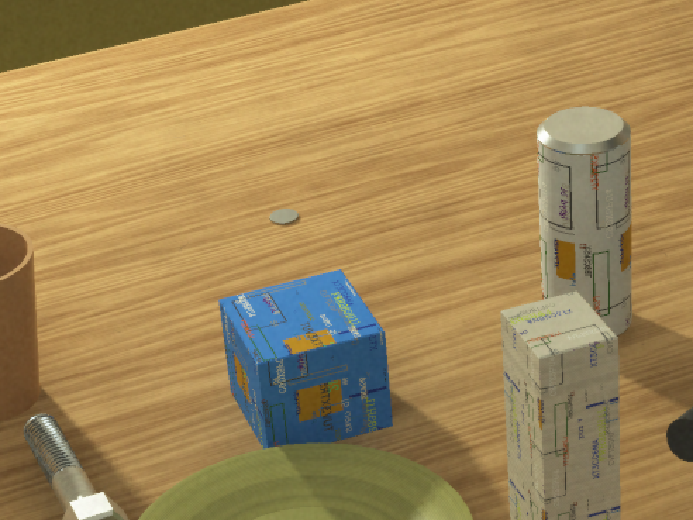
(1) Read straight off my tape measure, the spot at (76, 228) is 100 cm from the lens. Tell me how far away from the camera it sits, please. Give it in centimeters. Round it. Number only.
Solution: 100
